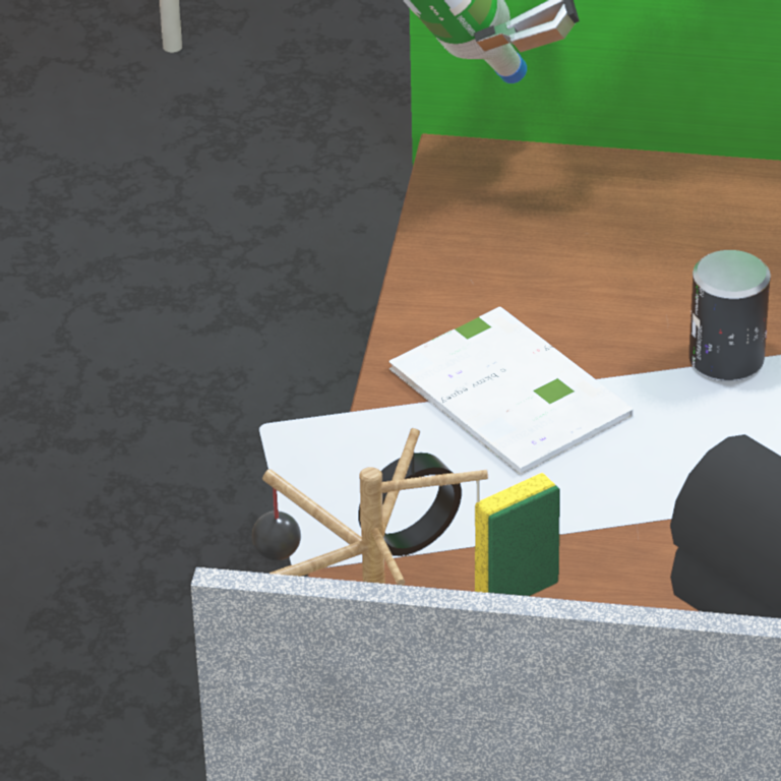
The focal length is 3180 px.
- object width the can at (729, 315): 0.07 metres.
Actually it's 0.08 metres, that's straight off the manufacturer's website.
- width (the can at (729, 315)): 0.08 metres.
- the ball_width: 0.04 metres.
